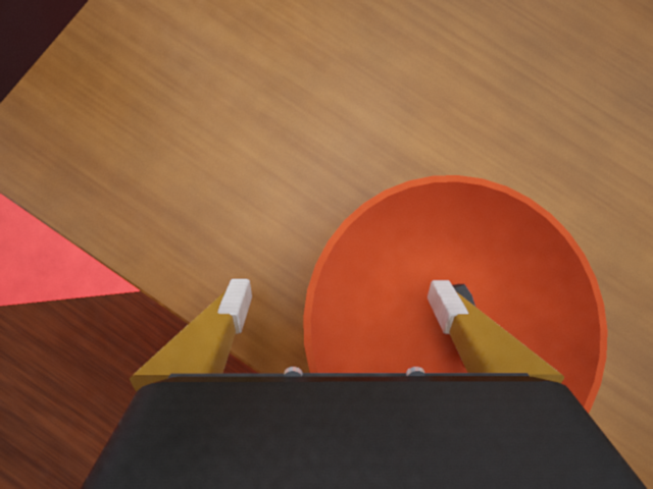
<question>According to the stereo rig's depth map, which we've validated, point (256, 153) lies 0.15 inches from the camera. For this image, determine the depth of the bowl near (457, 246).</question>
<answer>5.9 inches</answer>
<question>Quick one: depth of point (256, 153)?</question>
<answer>That 0.15 inches doesn't fit this picture. I'd estimate 6.2 inches.</answer>
